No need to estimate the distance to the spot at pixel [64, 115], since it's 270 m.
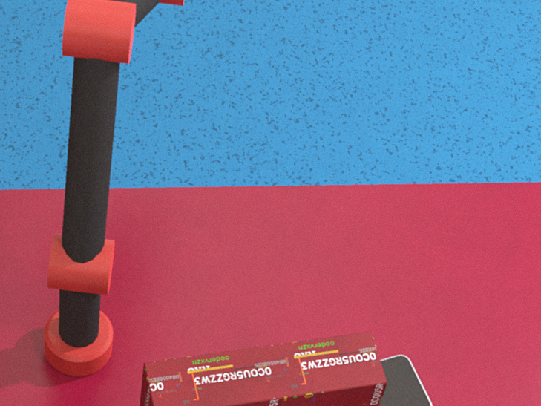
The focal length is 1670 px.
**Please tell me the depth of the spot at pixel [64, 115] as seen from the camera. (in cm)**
That 270 m doesn't fit this picture. I'd estimate 271 centimeters.

